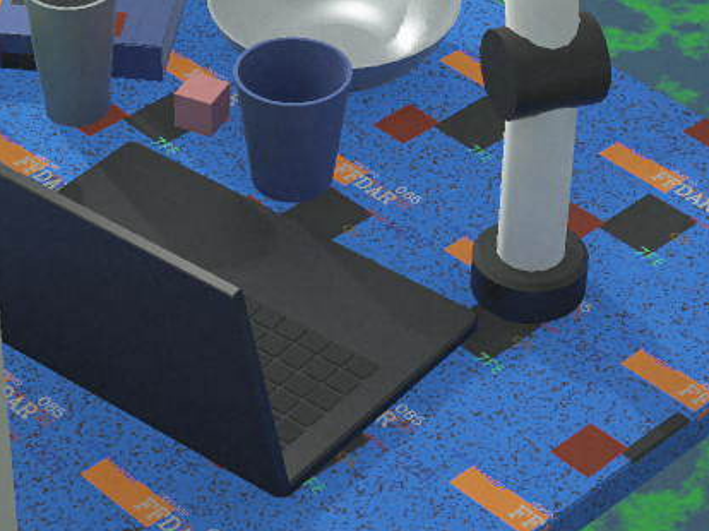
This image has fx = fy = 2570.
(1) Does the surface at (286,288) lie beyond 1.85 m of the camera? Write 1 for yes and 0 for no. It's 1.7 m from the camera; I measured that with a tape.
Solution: 0
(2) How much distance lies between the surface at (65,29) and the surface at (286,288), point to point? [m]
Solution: 0.26 m
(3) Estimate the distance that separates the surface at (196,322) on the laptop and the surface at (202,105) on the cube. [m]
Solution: 0.4 m
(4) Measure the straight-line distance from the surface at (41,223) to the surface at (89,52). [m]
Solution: 0.33 m
